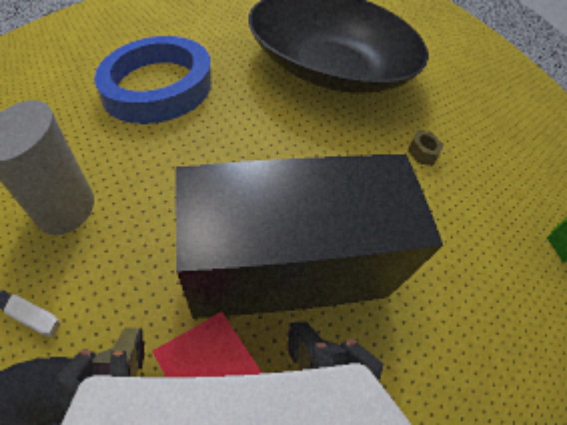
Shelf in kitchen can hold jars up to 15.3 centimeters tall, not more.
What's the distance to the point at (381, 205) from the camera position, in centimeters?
Roughly 16.7 cm
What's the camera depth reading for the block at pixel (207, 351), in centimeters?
Roughly 15.3 cm
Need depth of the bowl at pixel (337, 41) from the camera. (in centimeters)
Roughly 36.6 cm
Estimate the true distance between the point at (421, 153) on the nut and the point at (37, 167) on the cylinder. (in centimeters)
Roughly 27.1 cm
